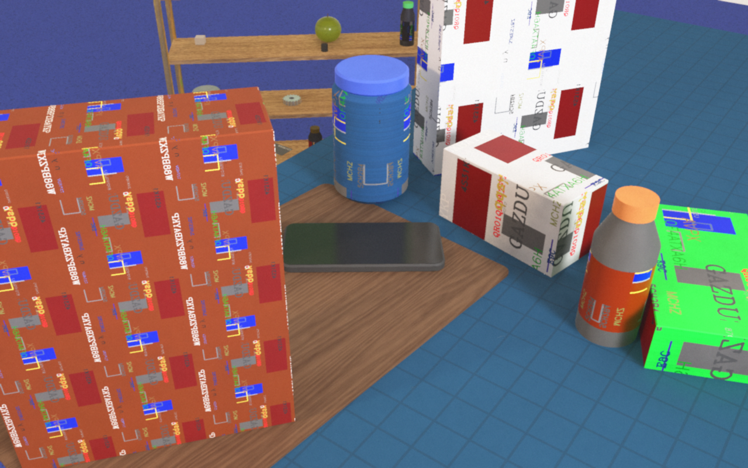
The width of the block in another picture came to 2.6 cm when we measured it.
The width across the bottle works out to 4.6 cm.
